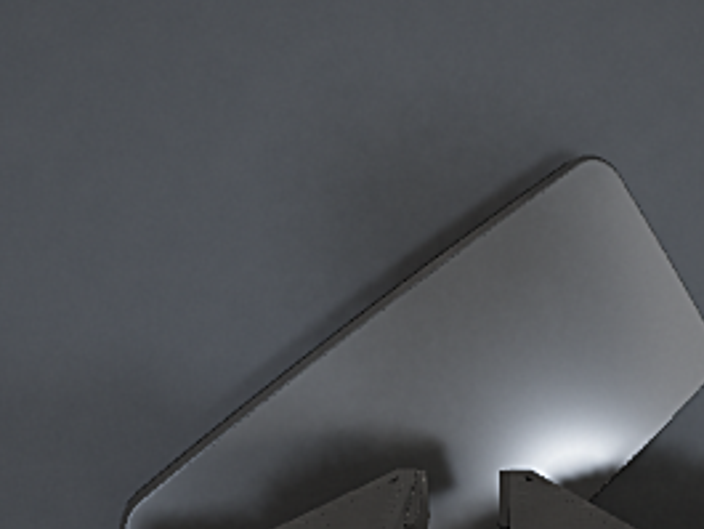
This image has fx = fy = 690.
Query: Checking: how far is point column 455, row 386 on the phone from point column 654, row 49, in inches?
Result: I'd say 4.8 in.
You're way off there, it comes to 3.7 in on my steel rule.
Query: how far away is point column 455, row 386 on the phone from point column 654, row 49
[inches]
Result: That's given as 3.7 in.
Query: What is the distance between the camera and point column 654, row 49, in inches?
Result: The depth is 5.8 in.
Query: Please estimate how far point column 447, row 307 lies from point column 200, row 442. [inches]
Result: 1.9 in
